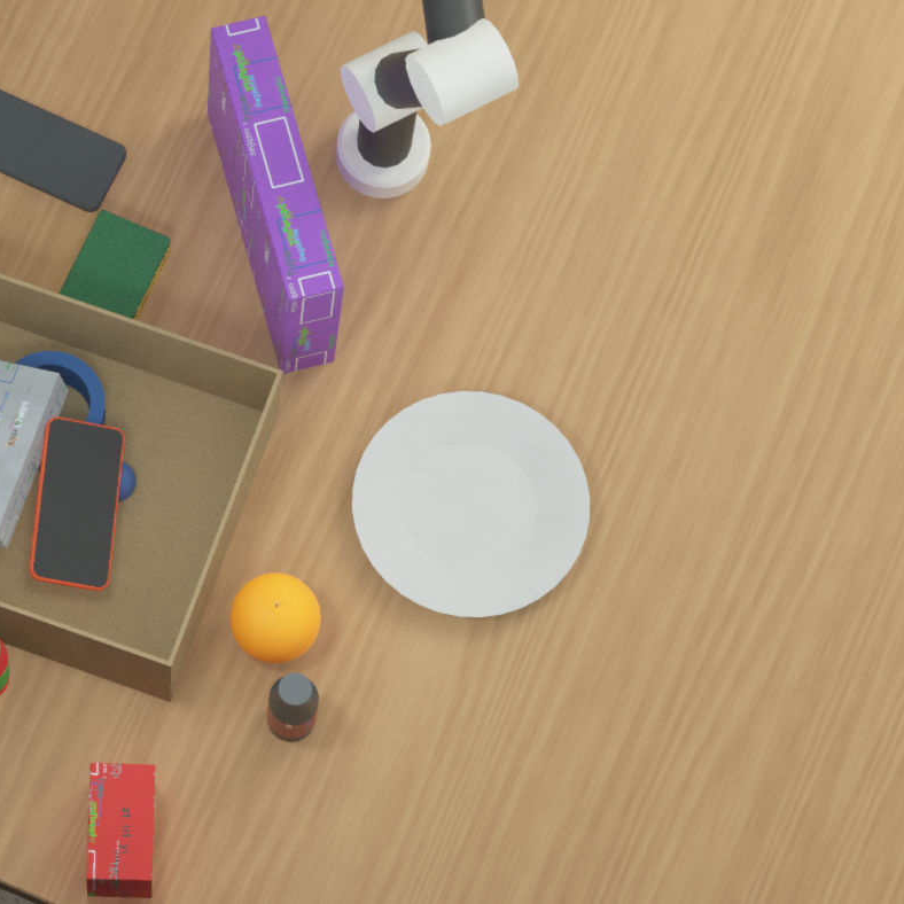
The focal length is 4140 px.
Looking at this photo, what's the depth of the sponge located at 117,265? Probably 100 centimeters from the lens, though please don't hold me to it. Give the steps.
Physical size ≈ 7.8 cm
Opposite edges: (80, 249), (153, 285)
Size in the image = √((153 − 80)² + (285 − 249)²) = 81 px
Depth = focal length × physical size / size in the image = 4140 × 7.8 / 81 = 398.7 cm
